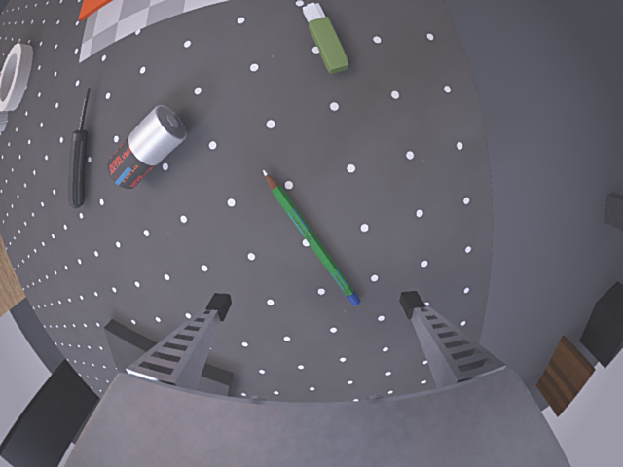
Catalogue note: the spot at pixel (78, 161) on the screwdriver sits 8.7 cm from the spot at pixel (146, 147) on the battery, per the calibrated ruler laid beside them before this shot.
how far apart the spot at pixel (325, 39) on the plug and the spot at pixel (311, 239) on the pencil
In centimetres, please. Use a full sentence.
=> The Euclidean distance from the spot at pixel (325, 39) on the plug to the spot at pixel (311, 239) on the pencil measures 11.3 cm.
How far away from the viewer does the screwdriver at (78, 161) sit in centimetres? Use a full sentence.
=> The depth of the screwdriver at (78, 161) is 11.5 cm.
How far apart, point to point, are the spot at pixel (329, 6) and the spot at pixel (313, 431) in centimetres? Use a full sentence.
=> The spot at pixel (329, 6) and the spot at pixel (313, 431) are 18.2 cm apart.
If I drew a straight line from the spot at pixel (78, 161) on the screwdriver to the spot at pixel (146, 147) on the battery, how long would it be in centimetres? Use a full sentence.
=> Measured point to point, the spot at pixel (78, 161) on the screwdriver and the spot at pixel (146, 147) on the battery are 8.7 cm apart.
